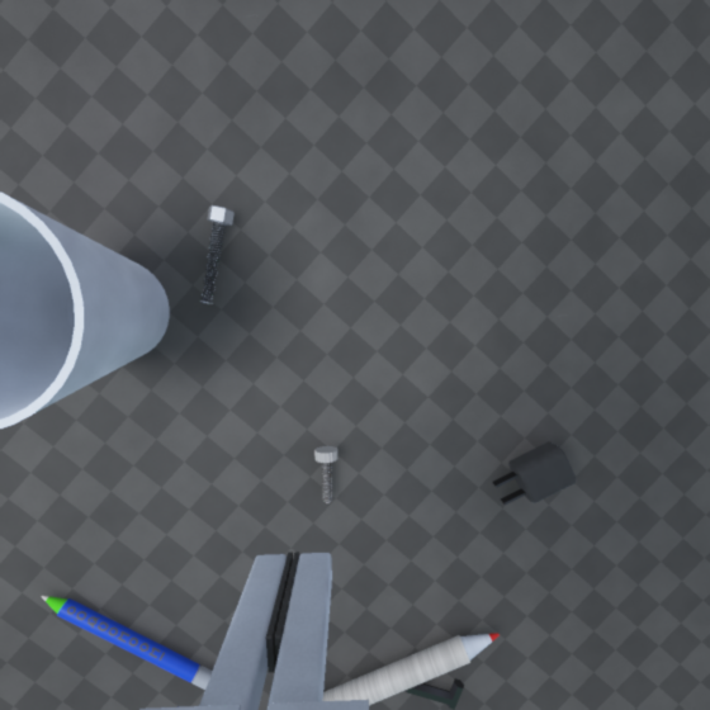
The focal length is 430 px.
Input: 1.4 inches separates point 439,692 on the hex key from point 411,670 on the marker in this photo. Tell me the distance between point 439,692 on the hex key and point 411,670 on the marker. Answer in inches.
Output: 1.4 inches
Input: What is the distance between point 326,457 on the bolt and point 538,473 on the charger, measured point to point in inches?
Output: around 5.4 inches
